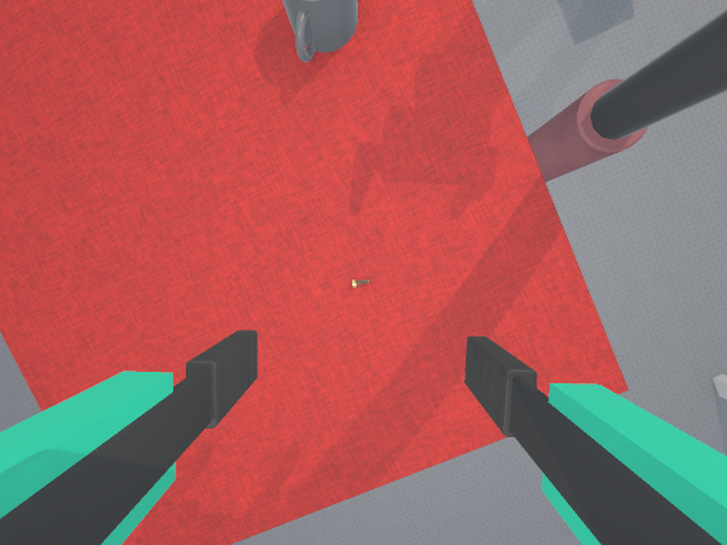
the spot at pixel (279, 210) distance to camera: 394 mm
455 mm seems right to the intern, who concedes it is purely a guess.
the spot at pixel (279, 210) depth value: 394 mm
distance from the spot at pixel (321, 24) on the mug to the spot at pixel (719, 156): 1484 mm
